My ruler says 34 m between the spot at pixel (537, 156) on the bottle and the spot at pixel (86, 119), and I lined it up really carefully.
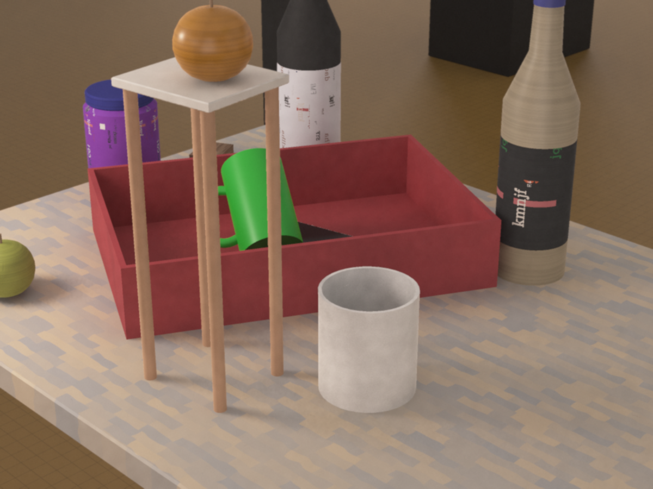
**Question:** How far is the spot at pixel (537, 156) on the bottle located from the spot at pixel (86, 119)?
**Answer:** That 34 m doesn't fit this picture. I'd estimate 0.535 m.

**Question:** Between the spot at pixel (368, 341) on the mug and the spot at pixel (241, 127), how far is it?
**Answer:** approximately 2.875 m

